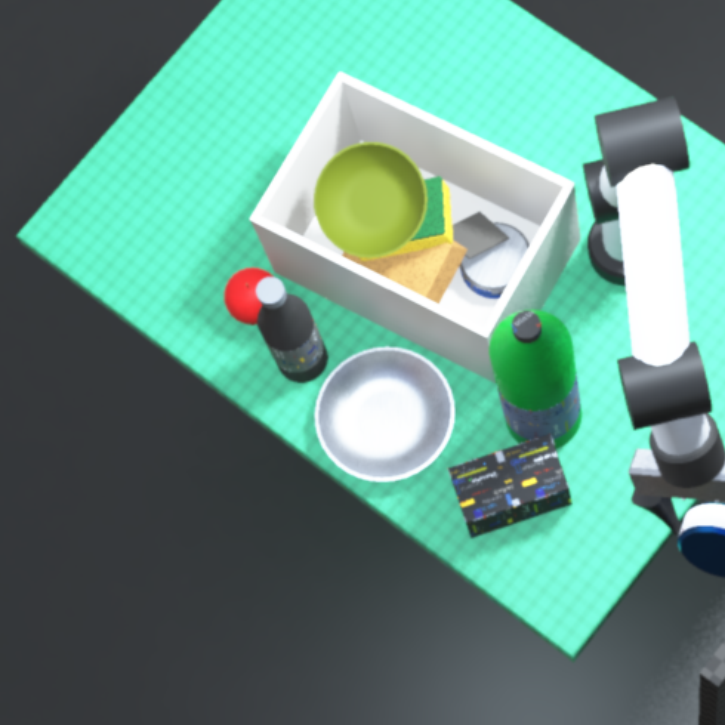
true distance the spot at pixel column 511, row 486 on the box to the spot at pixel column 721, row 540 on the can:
0.35 metres
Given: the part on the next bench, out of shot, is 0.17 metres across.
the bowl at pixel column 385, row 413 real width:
0.16 metres
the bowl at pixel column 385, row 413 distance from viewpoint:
2.76 metres
